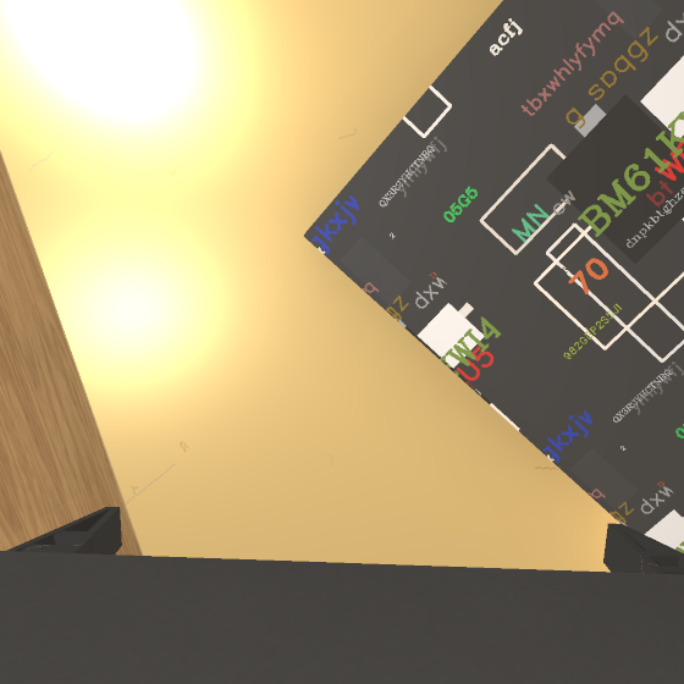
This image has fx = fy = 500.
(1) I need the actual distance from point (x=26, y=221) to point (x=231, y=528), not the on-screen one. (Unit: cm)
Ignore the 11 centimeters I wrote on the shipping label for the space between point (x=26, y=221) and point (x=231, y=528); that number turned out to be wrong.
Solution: About 14.3 cm, straight-line.
